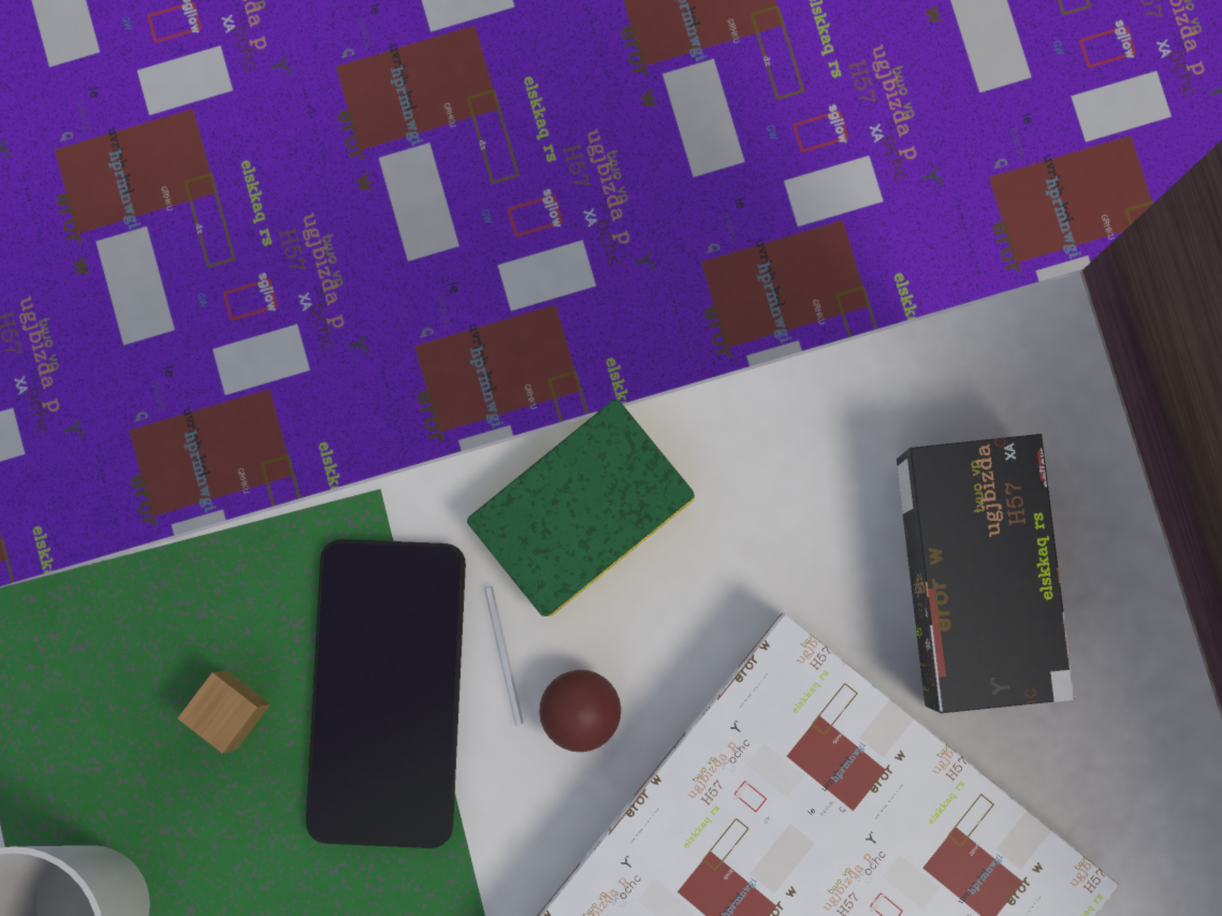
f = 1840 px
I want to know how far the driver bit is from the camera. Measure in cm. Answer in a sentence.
The camera is separated from the driver bit by 98.2 cm.
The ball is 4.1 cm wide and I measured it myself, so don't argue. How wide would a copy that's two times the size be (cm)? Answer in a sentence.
That would be 8.2 cm.
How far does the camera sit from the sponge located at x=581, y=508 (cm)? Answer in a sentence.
The camera sees the sponge located at x=581, y=508 at a depth of 95.9 cm.
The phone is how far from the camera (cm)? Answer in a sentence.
Relative to the camera, the phone sits at a depth of 97.4 cm.
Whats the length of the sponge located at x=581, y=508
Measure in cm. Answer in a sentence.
The true length of the sponge located at x=581, y=508, not its pixel size, is 10.2 cm.
